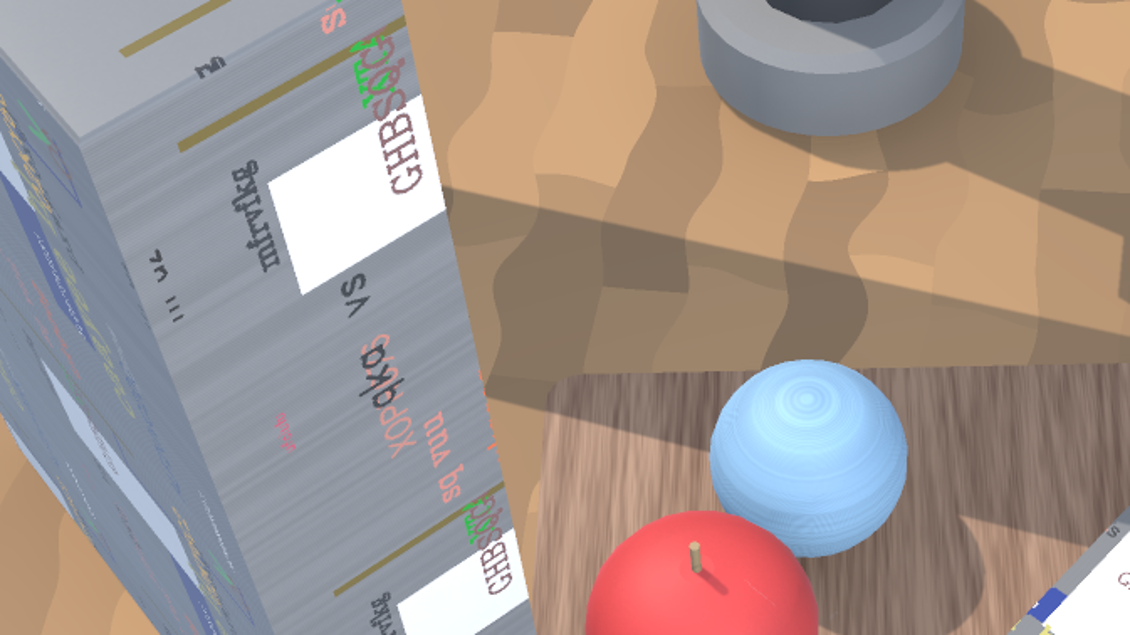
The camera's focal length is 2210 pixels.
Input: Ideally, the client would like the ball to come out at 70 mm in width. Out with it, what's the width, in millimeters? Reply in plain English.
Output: In reality, the ball is 51 mm wide.
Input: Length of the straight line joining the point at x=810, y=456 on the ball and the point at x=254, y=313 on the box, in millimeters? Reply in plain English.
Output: A straight line from the point at x=810, y=456 on the ball to the point at x=254, y=313 on the box would be 236 mm long.
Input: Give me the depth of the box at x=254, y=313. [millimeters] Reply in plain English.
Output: The box at x=254, y=313 sits 360 mm from the camera.
